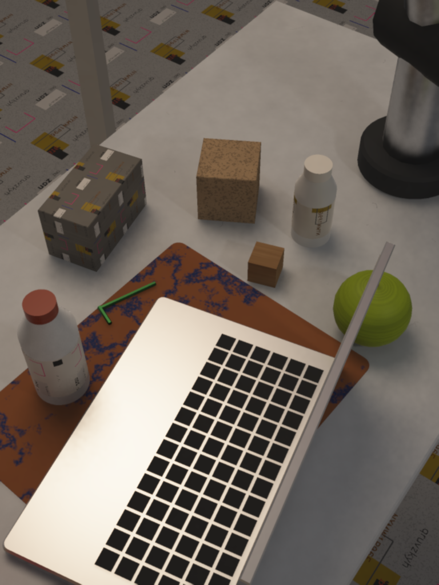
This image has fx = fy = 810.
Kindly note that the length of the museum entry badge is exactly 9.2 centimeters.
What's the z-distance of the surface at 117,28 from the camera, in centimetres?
283.9 centimeters

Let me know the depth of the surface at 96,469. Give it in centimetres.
74.1 centimeters

